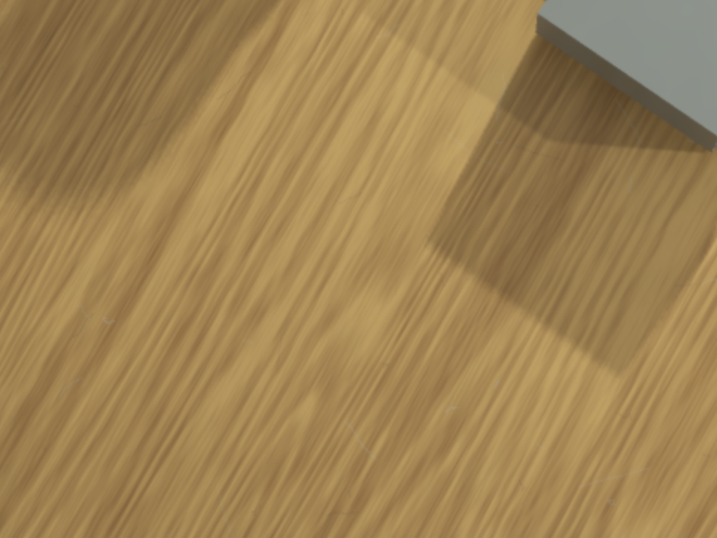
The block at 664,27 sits 889 mm from the camera.
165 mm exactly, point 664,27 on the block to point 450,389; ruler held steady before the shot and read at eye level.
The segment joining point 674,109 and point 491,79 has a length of 79 mm.
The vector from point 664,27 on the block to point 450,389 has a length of 165 mm.
